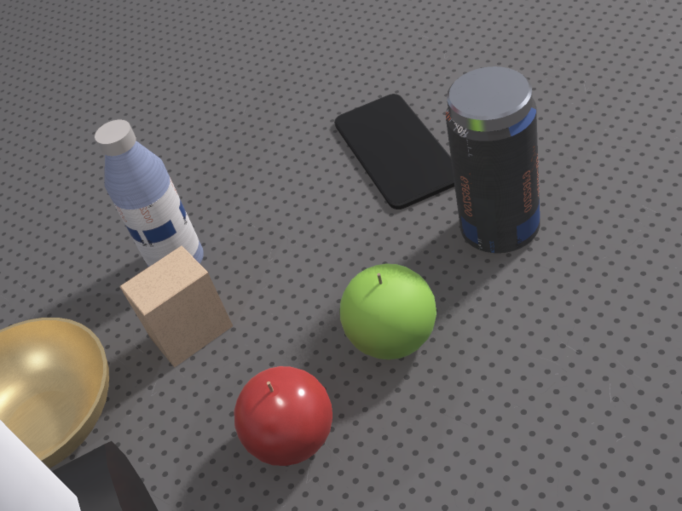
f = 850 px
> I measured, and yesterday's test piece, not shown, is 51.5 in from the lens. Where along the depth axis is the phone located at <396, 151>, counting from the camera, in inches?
Around 32.9 in.
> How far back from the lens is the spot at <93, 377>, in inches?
Its depth is about 27.9 in.
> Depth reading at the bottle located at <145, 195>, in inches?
I'd say 28 in.
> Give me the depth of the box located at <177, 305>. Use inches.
Approximately 26.9 in.
